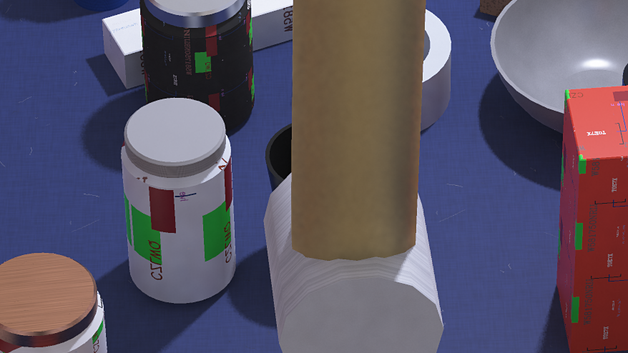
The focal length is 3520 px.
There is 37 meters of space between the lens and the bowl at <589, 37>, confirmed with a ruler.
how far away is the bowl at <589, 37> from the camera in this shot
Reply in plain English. About 2.68 meters, going by the photo. Is 37 meters a typo?
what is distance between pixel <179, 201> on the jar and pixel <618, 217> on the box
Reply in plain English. Around 0.3 meters.
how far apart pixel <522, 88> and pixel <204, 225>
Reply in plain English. 0.32 meters or so.
